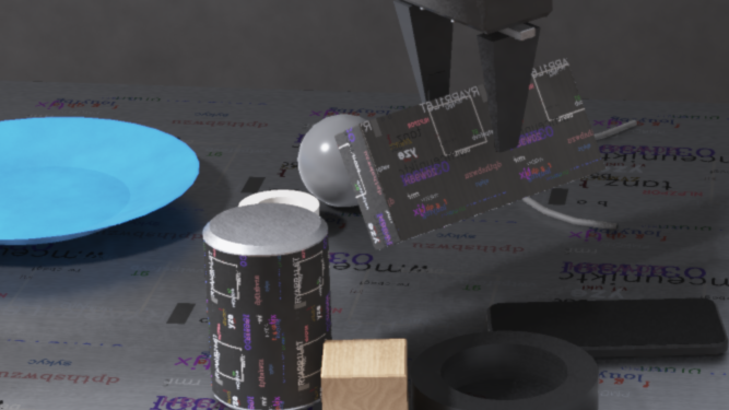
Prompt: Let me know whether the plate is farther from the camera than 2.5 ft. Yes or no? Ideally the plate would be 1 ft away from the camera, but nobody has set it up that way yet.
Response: Yes

